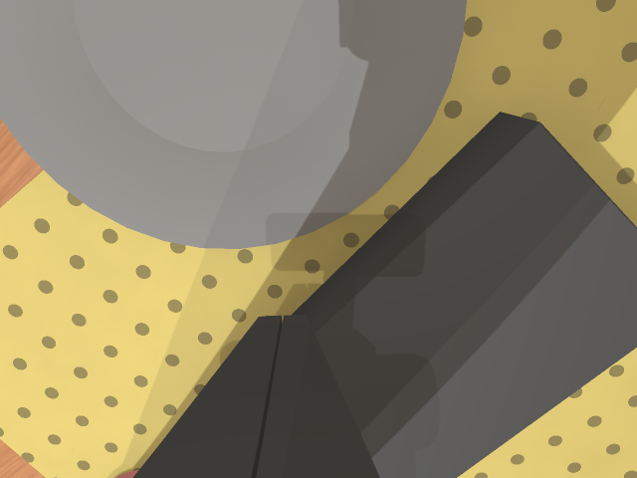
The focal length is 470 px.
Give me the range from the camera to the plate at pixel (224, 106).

~0.235 meters

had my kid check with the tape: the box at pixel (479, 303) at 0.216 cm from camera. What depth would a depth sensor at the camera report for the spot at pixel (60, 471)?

~0.326 meters

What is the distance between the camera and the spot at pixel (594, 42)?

~0.223 meters

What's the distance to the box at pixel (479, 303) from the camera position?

It looks closer to 0.216 meters, so I'd double-check that 0.216 cm.

